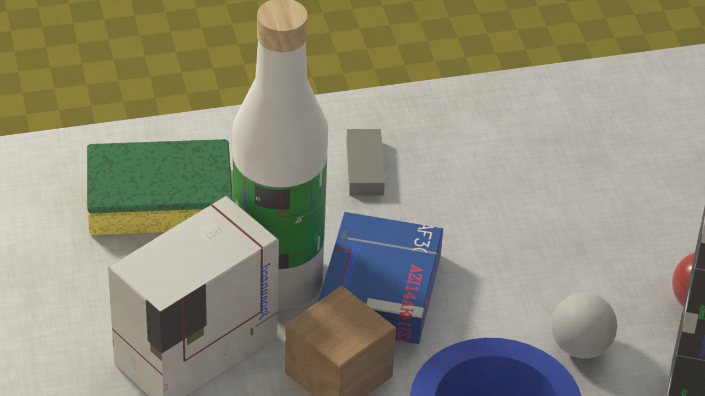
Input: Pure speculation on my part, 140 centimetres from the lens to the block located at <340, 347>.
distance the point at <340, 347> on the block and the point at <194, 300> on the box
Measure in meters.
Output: 0.1 m
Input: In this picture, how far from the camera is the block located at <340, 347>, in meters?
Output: 1.36 m
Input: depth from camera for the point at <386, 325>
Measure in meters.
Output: 1.38 m
